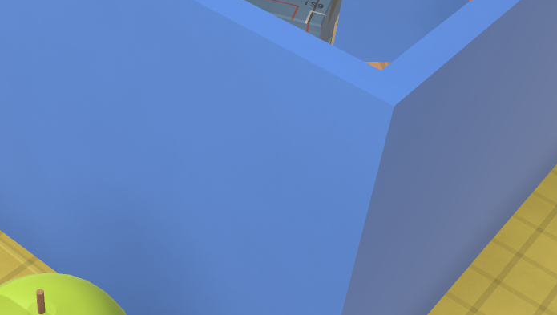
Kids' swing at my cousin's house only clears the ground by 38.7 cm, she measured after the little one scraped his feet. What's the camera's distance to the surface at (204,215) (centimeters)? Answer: 32.4
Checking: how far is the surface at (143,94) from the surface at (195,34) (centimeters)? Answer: 3.9
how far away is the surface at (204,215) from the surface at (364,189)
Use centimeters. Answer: 7.4
